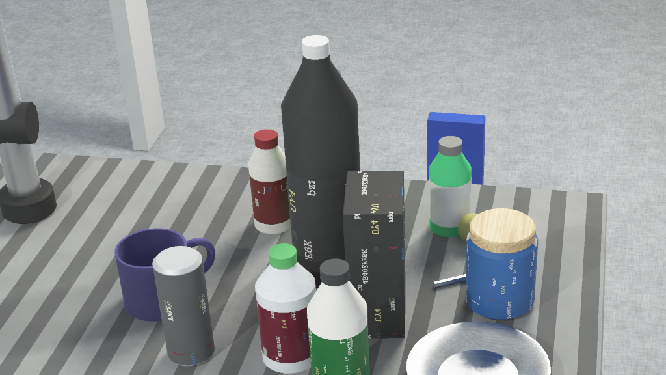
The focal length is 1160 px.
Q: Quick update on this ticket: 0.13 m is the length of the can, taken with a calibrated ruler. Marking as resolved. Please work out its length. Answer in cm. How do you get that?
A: Real size ≈ 13.0 cm (from the question)
So the length is 13.0 cm.
